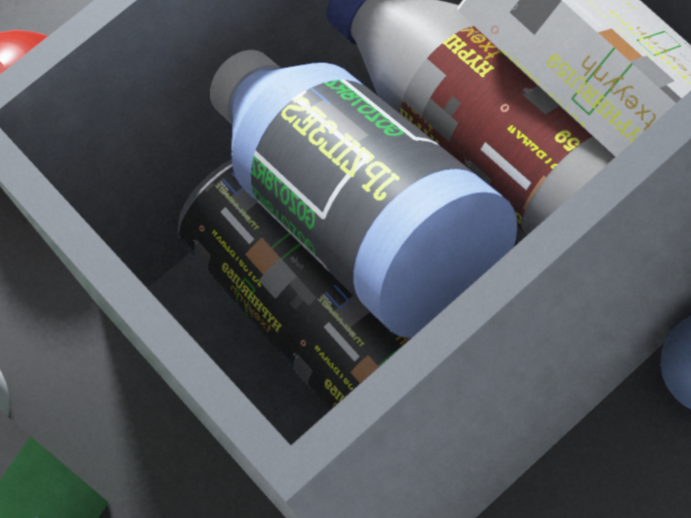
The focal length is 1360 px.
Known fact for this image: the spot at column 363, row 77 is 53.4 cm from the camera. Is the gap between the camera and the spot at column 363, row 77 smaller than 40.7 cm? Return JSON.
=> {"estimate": false}
